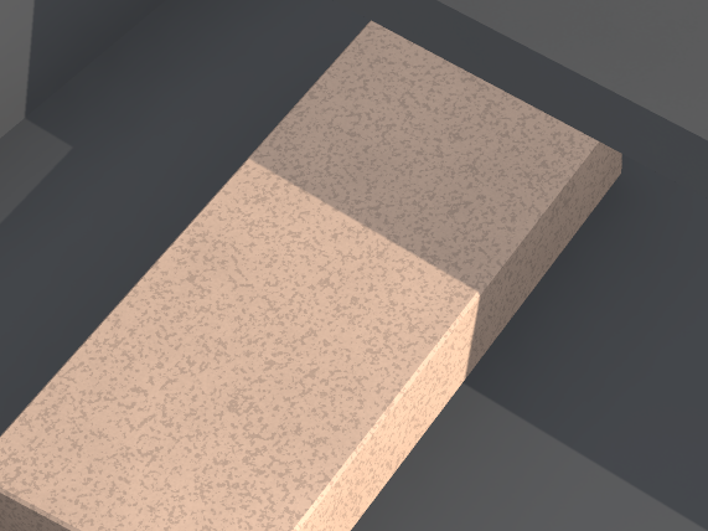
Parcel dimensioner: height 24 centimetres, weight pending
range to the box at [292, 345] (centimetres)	52.1
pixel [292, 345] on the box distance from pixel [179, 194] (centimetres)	8.1
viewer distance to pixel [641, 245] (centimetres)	56.3
